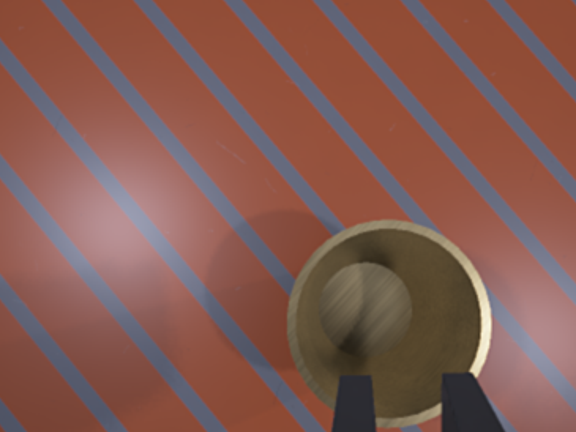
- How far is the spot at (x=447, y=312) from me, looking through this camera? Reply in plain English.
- Depth: 0.259 m.
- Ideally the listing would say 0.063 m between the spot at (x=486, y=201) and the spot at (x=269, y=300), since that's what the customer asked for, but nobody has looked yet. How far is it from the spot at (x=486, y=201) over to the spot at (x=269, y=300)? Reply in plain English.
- That's roughly 0.114 m.
